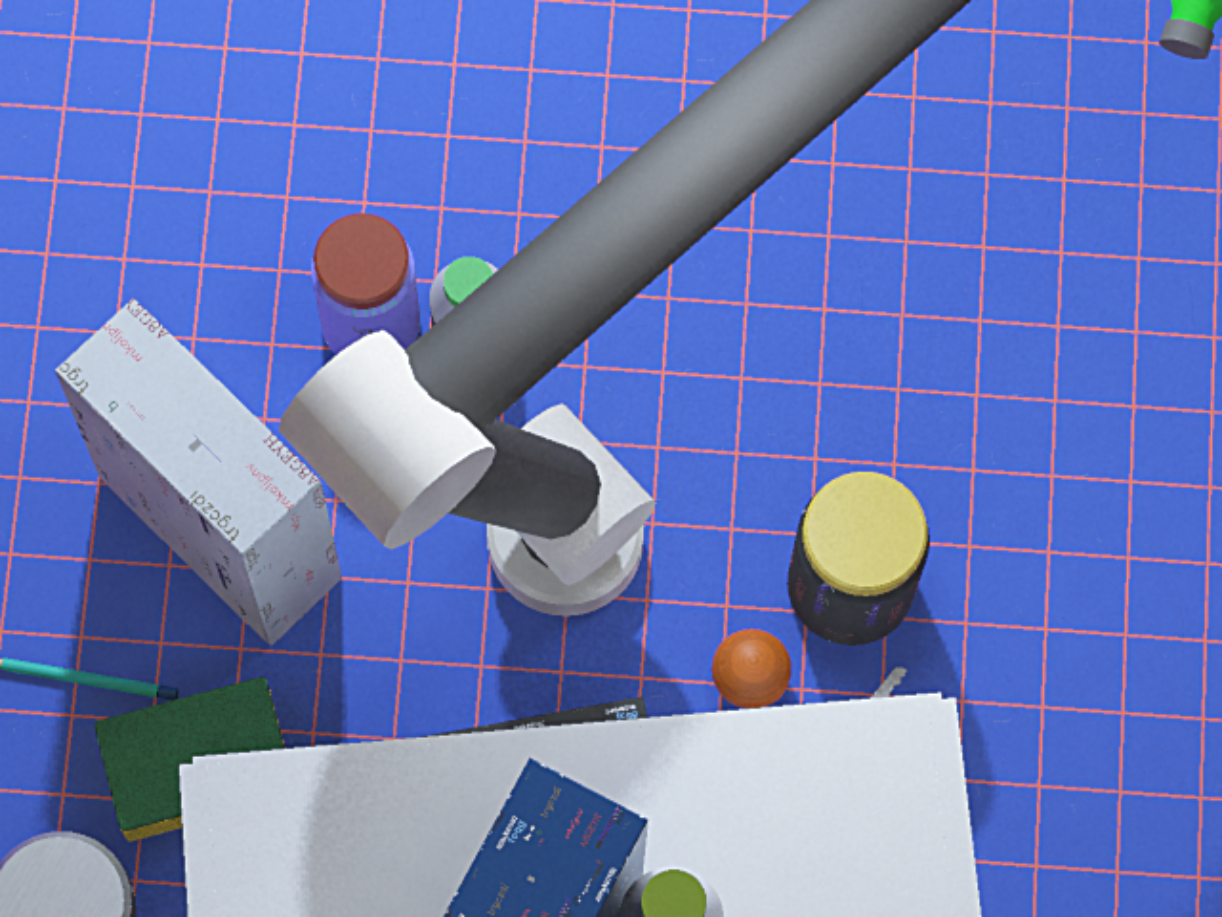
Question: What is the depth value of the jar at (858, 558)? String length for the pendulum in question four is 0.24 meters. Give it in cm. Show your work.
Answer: Physical span: about 7.5 cm
Edge pixels: (797, 538), (919, 578)
Span in pixels = sqrt((919 - 797)^2 + (578 - 538)^2) = 128 px
Focal length: about 3860 px
Depth = focal length * physical span / span in pixels = 3860 * 7.5 / 128 = 226.2 cm
